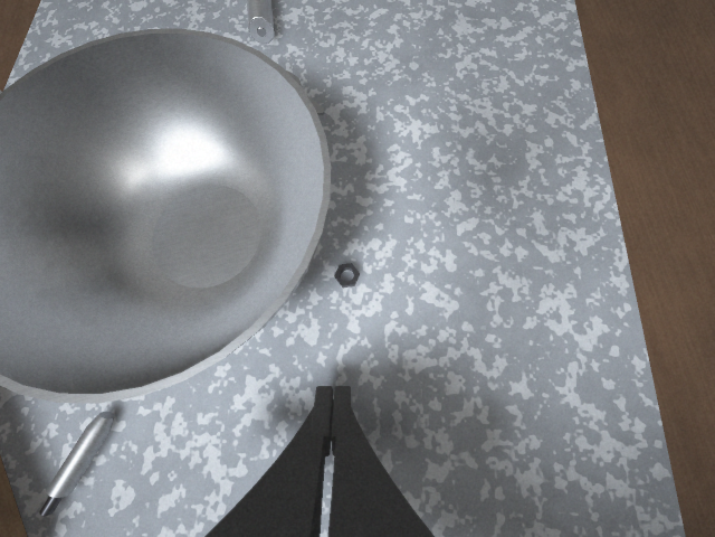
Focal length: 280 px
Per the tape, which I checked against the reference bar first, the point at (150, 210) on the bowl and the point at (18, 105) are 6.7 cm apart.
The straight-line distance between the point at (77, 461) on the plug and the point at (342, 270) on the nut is 16.4 cm.
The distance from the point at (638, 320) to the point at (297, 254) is 19.7 cm.
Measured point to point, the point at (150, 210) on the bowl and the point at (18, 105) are 6.7 cm apart.
